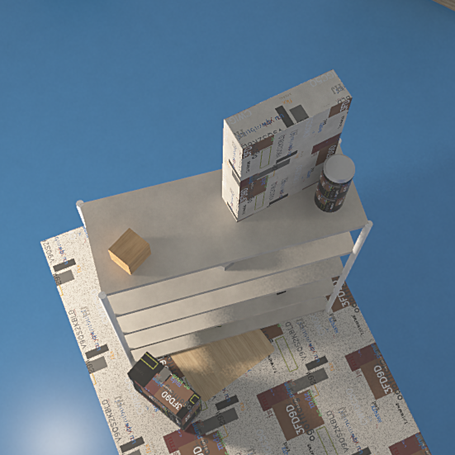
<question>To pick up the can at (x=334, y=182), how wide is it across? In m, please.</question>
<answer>about 0.05 metres</answer>
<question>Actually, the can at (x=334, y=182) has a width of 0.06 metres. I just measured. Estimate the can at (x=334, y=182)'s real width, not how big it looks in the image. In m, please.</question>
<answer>0.06 metres</answer>
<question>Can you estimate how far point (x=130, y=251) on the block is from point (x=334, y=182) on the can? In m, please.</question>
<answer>about 0.42 metres</answer>
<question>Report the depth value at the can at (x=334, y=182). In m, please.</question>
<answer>about 1.54 metres</answer>
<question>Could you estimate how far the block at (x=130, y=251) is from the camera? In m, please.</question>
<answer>about 1.553 metres</answer>
